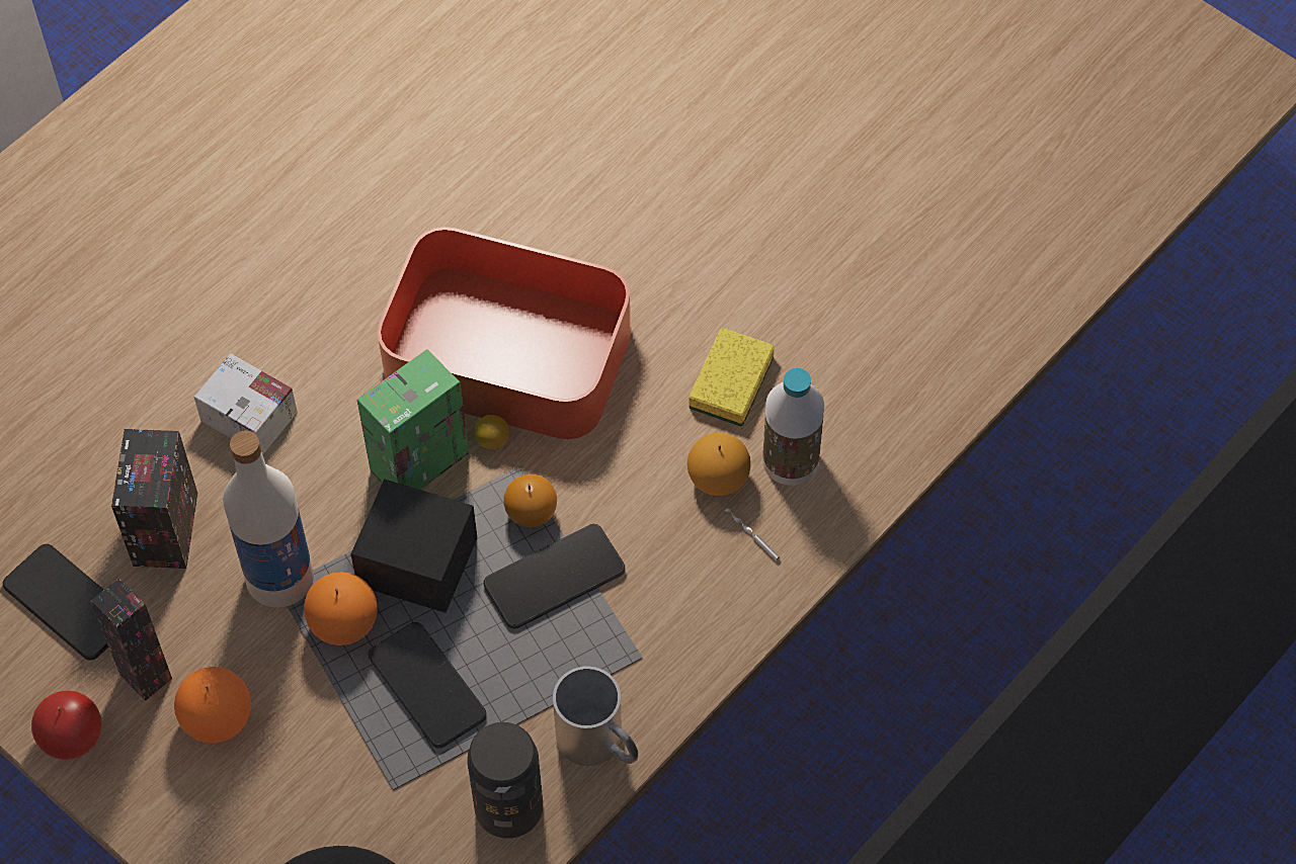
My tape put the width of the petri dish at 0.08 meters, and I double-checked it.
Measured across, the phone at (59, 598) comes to 0.07 meters.
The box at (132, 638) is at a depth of 2.9 meters.
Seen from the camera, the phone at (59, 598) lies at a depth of 3.07 meters.
